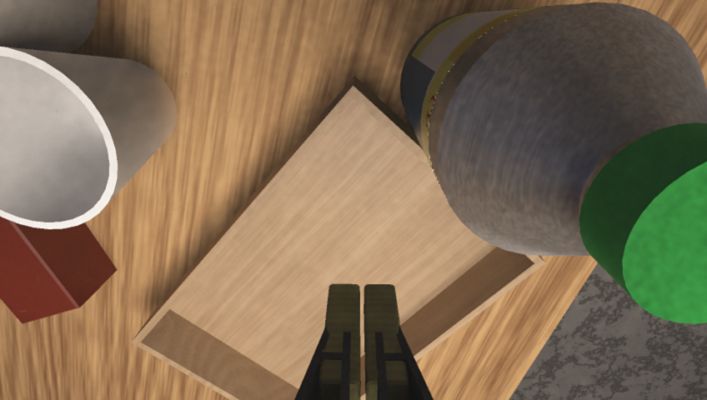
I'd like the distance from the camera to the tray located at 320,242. Close to 24.7 cm.
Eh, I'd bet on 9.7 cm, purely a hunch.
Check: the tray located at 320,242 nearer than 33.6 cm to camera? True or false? True
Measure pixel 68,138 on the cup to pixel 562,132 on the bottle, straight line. It comes to 22.3 cm.
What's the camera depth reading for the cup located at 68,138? About 19.9 cm from the camera.
